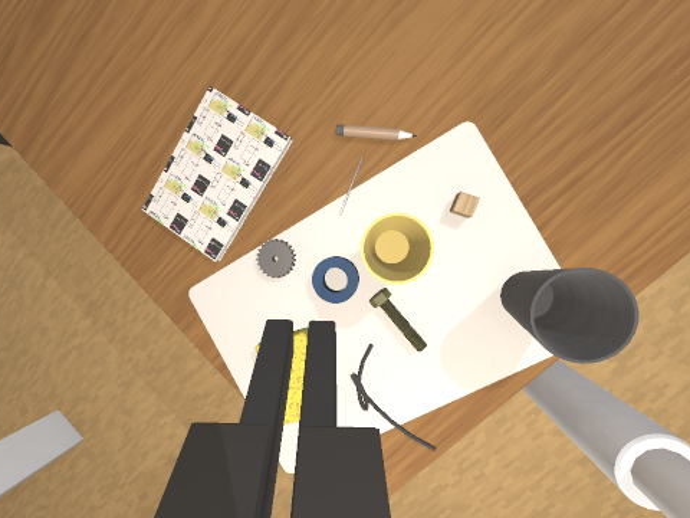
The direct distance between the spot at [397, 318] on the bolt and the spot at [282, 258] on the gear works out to 16.7cm.
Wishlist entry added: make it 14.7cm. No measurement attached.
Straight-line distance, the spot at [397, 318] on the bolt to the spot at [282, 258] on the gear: 16.7cm.
